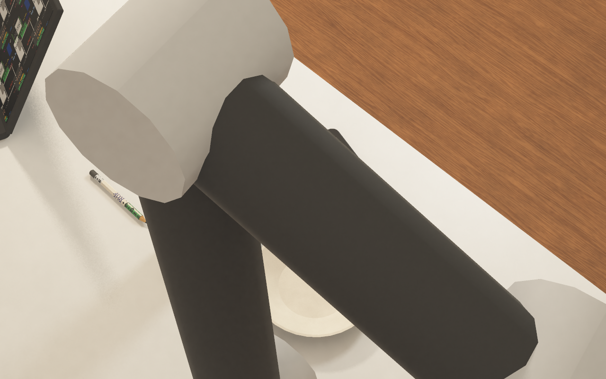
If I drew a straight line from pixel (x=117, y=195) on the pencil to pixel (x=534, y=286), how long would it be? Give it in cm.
74.9cm

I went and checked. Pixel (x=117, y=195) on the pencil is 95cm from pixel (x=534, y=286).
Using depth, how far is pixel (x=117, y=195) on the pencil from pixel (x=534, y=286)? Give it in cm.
95cm

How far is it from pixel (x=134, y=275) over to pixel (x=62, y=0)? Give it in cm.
61.9cm

